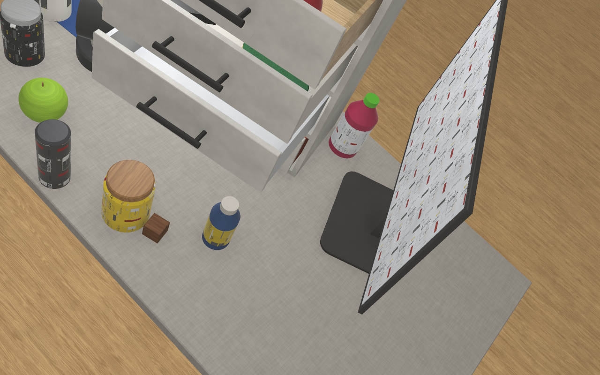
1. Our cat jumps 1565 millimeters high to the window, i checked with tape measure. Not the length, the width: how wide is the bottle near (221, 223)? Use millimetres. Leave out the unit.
50
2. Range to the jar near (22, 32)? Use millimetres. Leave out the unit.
1039
